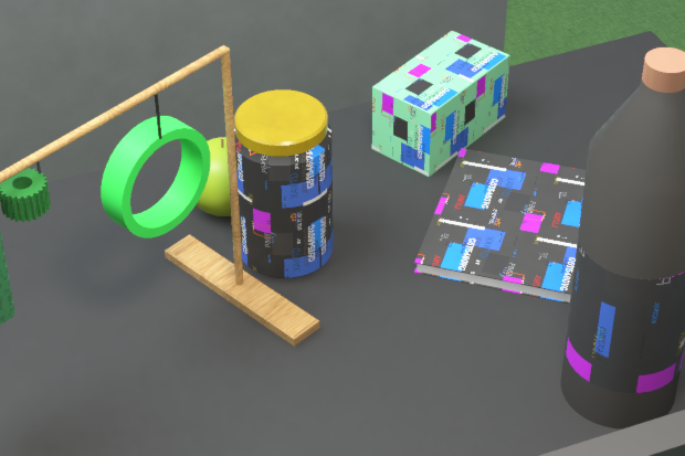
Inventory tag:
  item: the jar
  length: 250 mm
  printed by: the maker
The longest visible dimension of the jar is 250 mm.
